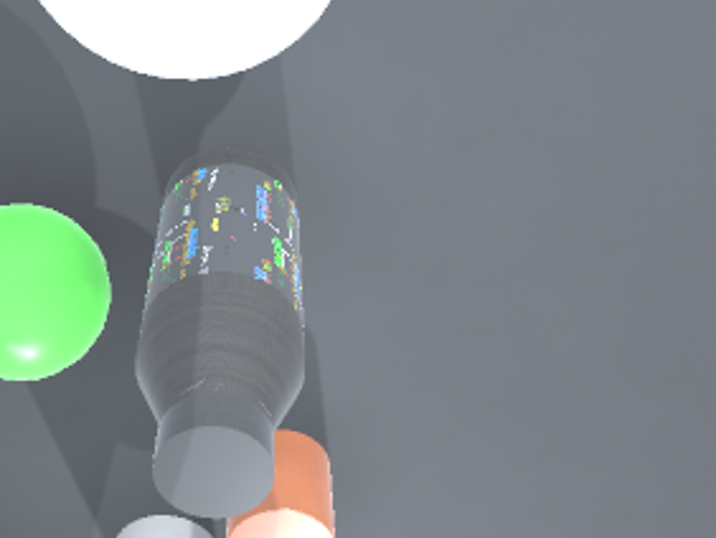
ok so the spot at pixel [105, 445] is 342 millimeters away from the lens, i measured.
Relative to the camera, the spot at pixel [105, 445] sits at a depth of 342 millimeters.
